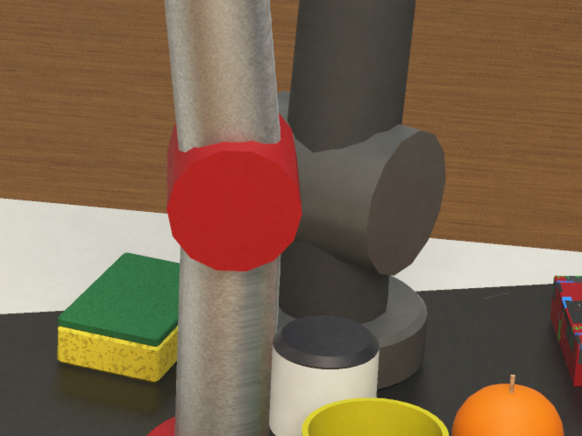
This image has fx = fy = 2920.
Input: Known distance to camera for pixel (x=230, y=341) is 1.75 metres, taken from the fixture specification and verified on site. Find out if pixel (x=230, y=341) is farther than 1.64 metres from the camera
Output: Yes
